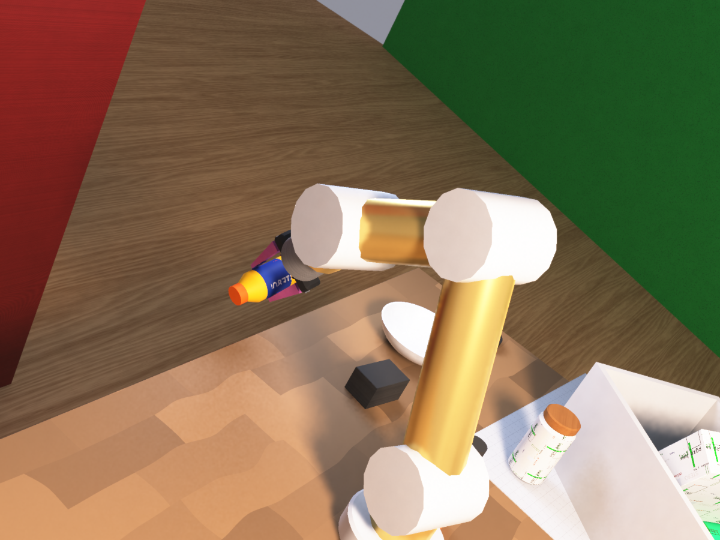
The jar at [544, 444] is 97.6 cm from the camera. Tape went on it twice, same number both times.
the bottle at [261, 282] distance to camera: 96.3 cm
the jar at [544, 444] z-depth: 97.6 cm
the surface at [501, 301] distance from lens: 73.6 cm
